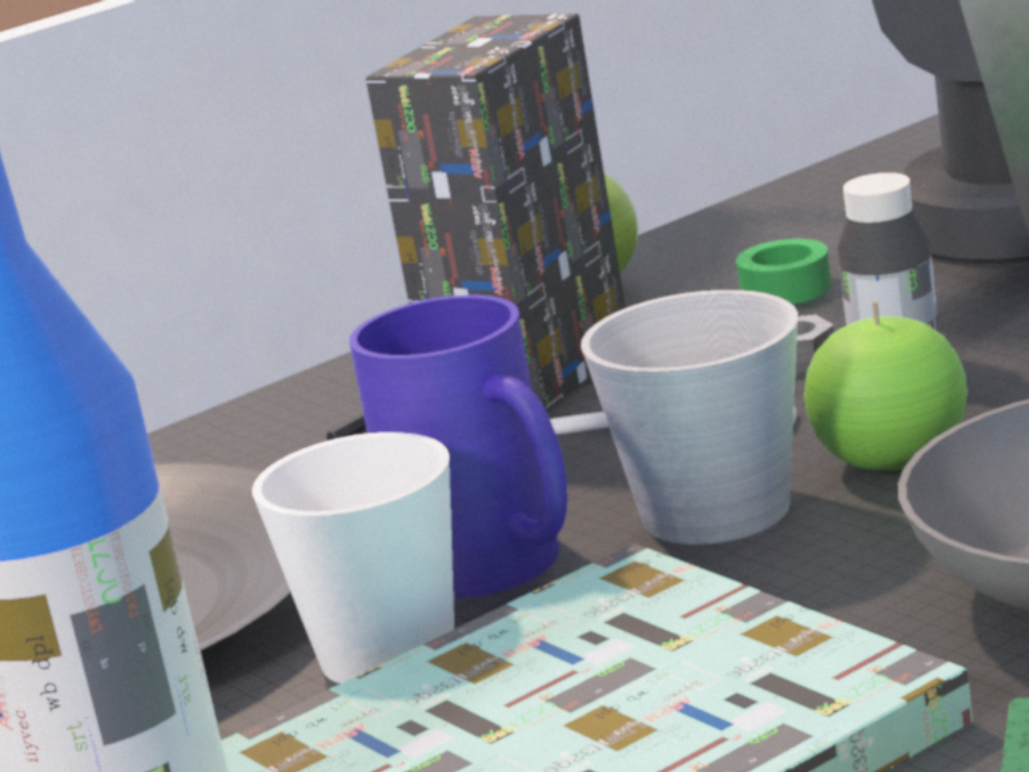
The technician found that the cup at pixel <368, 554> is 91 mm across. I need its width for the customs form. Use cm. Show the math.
Physical size: about 9.1 cm (as stated)
So the width is 9.1 cm.
